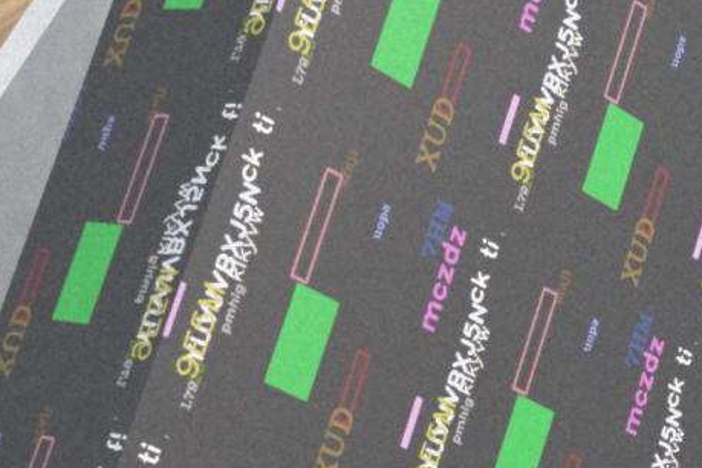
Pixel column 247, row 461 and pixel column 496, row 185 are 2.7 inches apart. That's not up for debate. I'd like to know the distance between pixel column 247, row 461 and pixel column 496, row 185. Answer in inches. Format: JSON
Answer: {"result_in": 2.7}
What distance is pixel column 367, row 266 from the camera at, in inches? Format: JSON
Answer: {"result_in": 18.3}
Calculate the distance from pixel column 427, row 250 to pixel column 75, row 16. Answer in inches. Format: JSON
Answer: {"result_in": 7}
